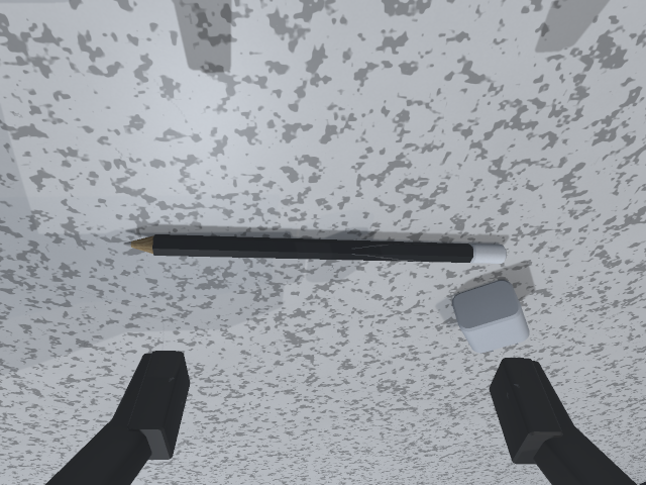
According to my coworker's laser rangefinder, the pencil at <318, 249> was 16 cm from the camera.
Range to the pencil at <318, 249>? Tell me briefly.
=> Depth: 16 cm.
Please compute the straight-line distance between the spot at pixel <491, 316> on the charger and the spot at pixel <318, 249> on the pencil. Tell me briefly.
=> 7.7 cm
